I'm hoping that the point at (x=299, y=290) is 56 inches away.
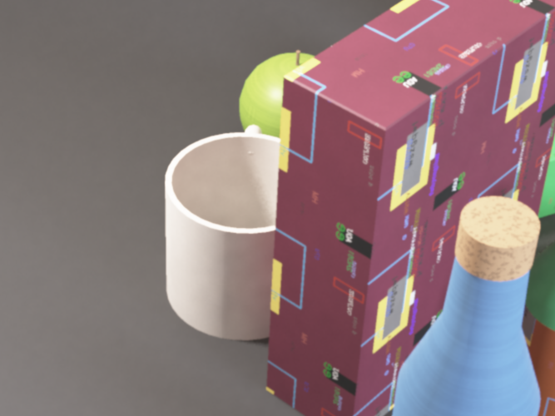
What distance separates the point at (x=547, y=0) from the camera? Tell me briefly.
Close to 28.2 inches.
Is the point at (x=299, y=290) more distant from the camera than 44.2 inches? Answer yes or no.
No
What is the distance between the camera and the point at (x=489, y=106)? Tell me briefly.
27.7 inches.
